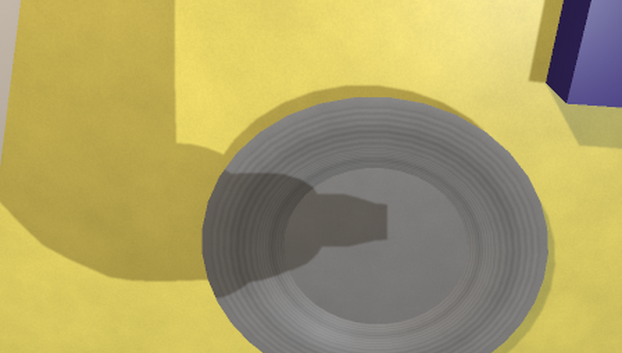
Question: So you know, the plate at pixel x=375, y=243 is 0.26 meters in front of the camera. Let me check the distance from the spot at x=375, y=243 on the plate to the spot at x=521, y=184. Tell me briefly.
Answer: The spot at x=375, y=243 on the plate and the spot at x=521, y=184 are 0.078 meters apart.

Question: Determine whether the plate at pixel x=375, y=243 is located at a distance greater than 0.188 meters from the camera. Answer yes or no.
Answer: yes

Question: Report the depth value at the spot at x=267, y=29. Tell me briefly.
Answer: The z-distance from the camera to the spot at x=267, y=29 is 0.23 meters.

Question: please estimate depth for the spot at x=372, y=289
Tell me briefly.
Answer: The distance from the camera to the spot at x=372, y=289 is 0.272 meters.

